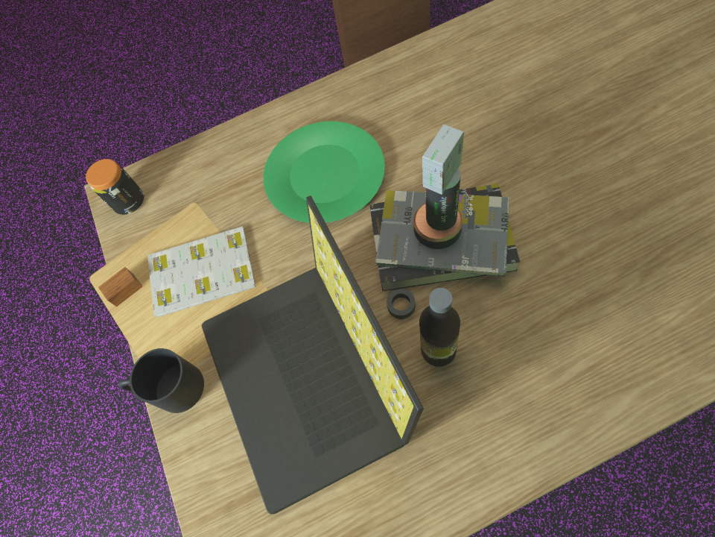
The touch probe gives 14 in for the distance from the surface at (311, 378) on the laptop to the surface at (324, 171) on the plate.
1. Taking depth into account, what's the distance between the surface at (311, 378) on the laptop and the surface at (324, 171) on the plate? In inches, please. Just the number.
14
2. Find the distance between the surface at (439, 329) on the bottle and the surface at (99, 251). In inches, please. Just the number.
60
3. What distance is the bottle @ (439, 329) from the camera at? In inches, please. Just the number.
24
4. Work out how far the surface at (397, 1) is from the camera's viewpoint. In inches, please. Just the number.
68
